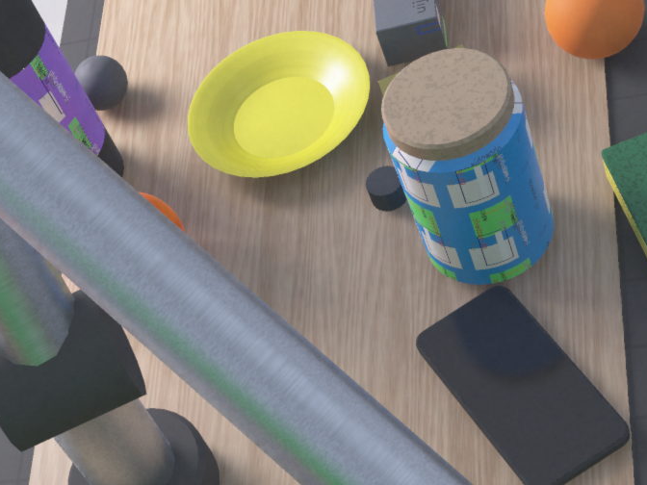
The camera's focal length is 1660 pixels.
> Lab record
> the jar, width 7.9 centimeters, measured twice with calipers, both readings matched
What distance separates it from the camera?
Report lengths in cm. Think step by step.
Physical size = 7.9 cm (your figure)
Edge pixels: (403, 191), (532, 142)
Size in pixels = √((532 - 403)² + (191 - 142)²) = 138 px
Distance = focal length × physical size / size in pixels = 1660 × 7.9 / 138 = 95.0 cm
